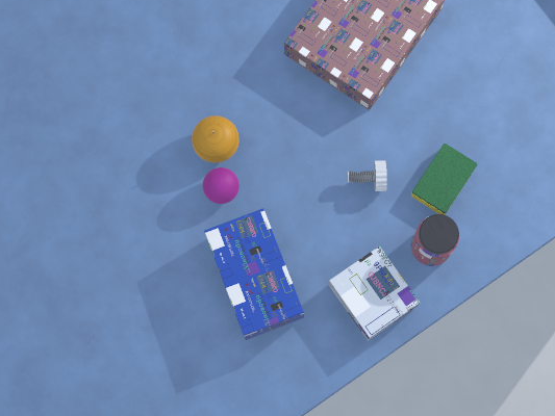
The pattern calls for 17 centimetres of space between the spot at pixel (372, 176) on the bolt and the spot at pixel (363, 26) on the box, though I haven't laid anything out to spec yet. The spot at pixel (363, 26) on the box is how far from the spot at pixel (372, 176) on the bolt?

24 centimetres

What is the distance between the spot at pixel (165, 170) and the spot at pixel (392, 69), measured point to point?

39 centimetres

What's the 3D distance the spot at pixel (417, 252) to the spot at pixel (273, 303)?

23 centimetres

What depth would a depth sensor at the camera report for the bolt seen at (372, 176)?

174 centimetres

